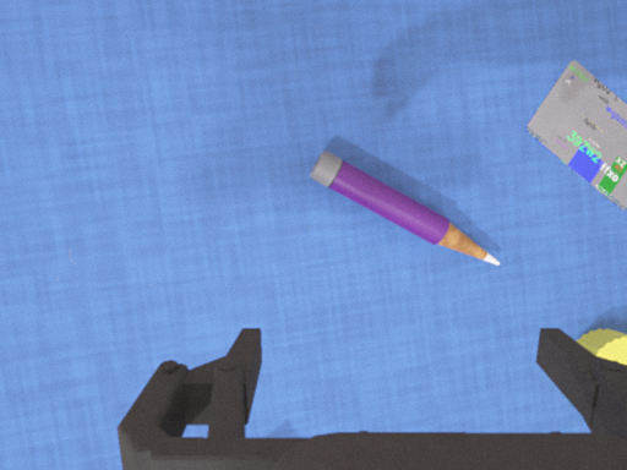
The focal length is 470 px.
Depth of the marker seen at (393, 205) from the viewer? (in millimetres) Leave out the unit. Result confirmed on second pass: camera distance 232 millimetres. 232
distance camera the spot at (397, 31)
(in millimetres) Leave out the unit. 244
